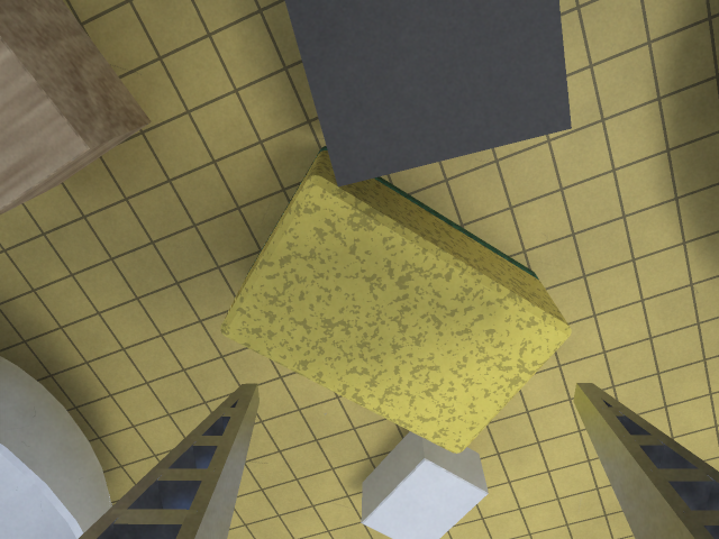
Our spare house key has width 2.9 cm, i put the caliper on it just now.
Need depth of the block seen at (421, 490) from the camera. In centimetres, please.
20.3
